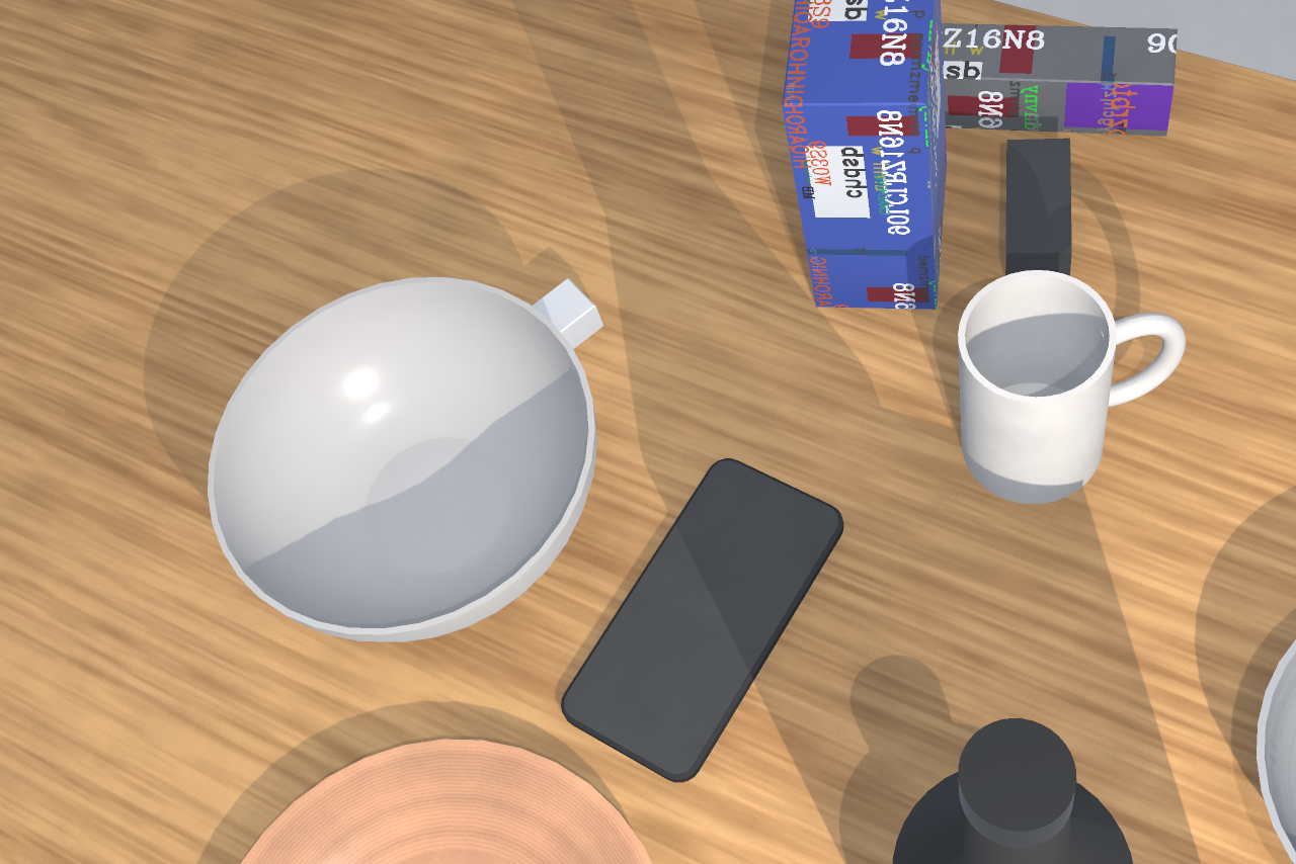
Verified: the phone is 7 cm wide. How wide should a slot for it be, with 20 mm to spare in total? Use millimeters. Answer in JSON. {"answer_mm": 90}
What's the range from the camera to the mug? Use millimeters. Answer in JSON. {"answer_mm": 761}
